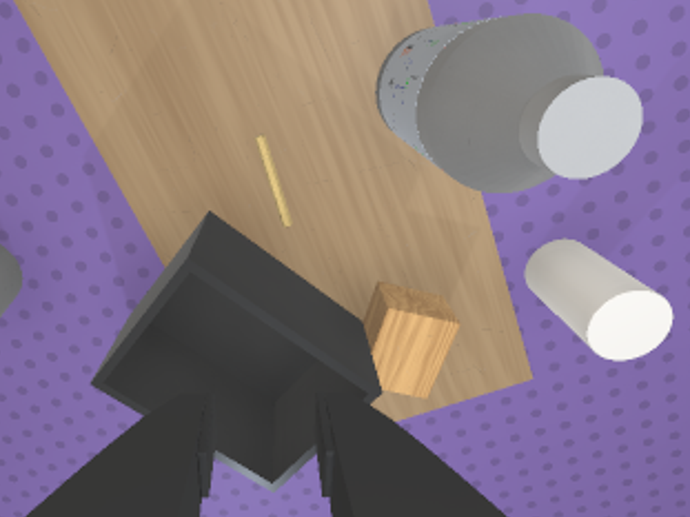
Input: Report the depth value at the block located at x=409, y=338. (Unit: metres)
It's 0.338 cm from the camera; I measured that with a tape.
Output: Roughly 0.338 m. The 0.338 cm figure must have the wrong number or unit.
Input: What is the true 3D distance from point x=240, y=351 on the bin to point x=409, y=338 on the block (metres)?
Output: 0.129 m
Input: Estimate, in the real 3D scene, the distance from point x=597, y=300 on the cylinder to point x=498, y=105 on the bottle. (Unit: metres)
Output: 0.171 m
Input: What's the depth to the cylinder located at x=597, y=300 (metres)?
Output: 0.303 m
